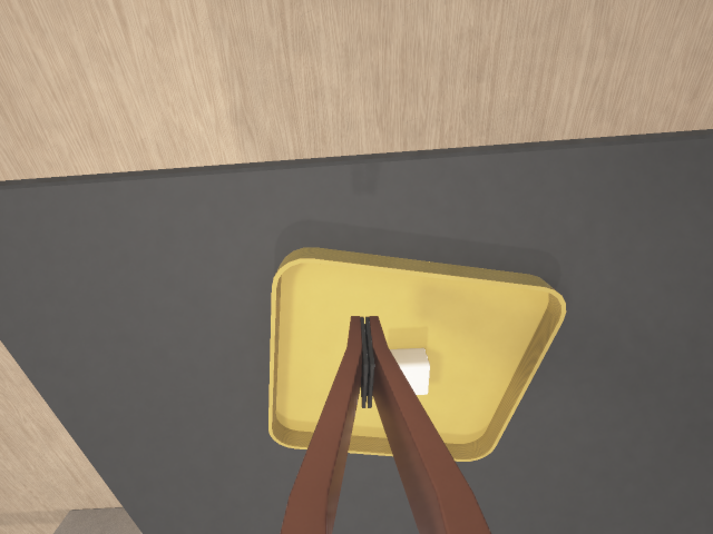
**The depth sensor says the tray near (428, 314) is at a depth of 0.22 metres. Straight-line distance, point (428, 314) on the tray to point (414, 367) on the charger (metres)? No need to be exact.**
0.04 metres

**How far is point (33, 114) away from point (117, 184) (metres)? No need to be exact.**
1.04 metres

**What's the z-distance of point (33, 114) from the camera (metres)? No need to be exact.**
0.82 metres

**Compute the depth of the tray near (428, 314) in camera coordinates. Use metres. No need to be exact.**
0.22 metres

